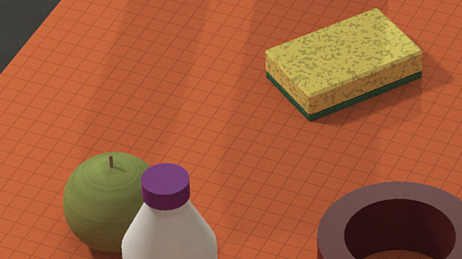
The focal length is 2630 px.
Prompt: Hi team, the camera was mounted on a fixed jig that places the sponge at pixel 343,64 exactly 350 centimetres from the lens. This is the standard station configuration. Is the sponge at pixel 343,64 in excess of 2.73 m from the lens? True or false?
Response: True.

